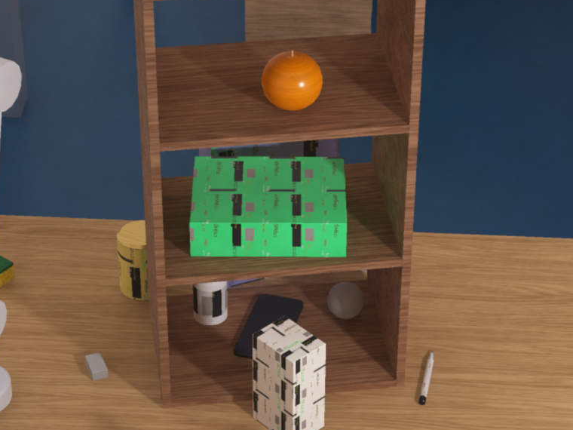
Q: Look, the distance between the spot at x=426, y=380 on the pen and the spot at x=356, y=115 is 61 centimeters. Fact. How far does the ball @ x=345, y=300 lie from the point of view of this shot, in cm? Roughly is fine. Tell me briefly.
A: That's 361 centimeters.
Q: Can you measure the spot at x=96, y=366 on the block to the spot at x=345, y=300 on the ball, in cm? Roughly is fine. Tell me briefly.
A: It comes to 51 centimeters.
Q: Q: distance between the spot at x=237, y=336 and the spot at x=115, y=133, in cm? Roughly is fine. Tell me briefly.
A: 245 centimeters
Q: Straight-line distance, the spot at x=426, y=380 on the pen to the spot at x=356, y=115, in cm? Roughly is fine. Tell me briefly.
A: It comes to 61 centimeters.
